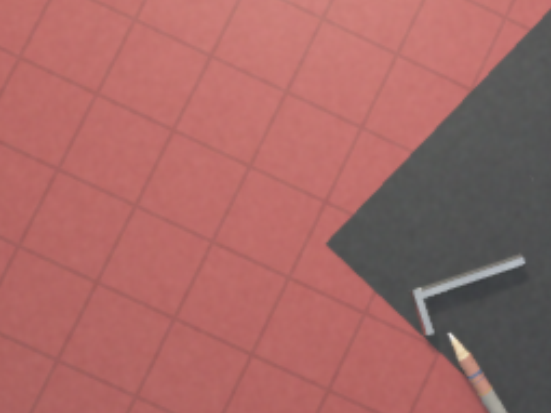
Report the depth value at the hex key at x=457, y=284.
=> about 345 mm
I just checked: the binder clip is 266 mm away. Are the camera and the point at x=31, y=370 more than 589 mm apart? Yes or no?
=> no
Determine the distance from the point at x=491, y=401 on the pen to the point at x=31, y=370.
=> about 294 mm
